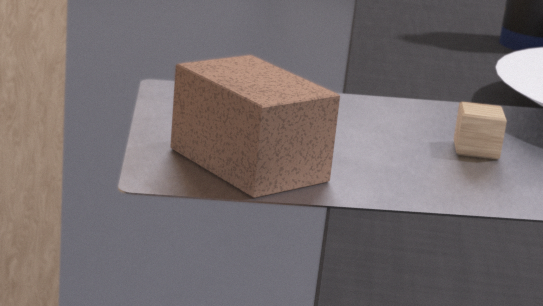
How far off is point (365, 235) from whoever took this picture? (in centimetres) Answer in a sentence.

The depth at point (365, 235) is 55.9 cm.

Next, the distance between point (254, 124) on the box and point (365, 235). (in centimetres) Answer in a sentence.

Going straight from point (254, 124) on the box to point (365, 235) covers 8.2 cm.

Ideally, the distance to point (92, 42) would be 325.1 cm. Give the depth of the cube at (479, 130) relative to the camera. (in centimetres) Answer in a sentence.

Measured from the camera, the cube at (479, 130) is 67.2 cm away.

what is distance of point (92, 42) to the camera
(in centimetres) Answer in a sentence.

The camera sees point (92, 42) at a depth of 346 cm.

